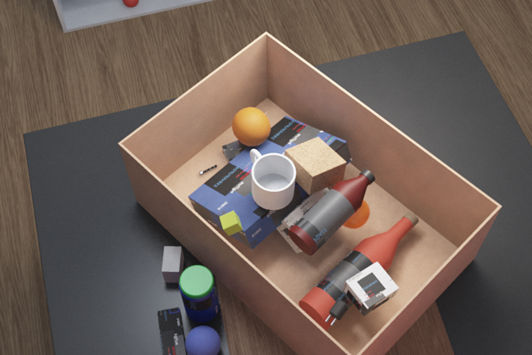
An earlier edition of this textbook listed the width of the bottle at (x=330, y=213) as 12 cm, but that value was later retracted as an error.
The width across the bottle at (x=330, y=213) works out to 6 cm.
